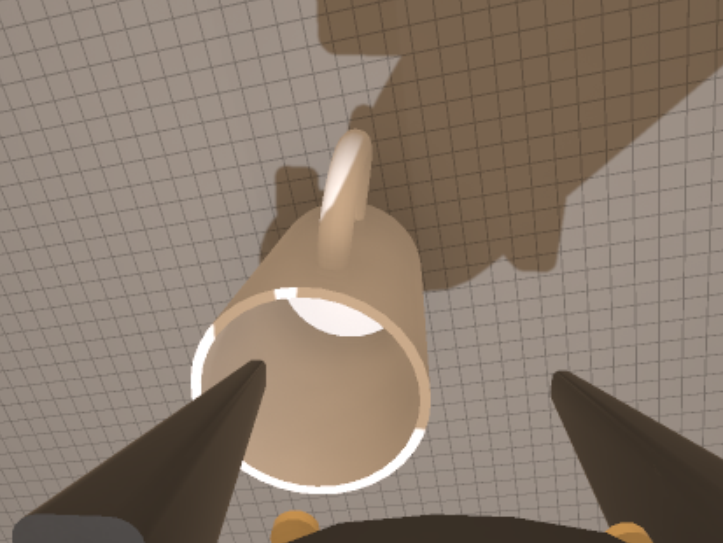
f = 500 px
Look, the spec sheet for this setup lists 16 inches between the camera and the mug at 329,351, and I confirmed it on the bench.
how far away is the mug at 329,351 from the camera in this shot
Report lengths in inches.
16
